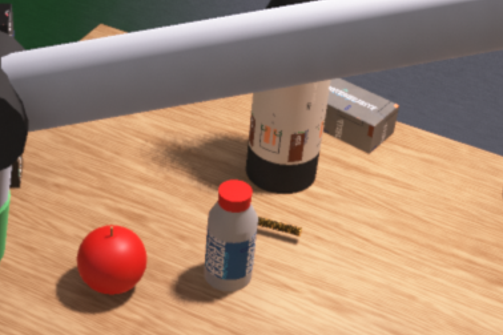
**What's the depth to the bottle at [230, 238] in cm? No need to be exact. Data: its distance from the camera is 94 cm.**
94 cm

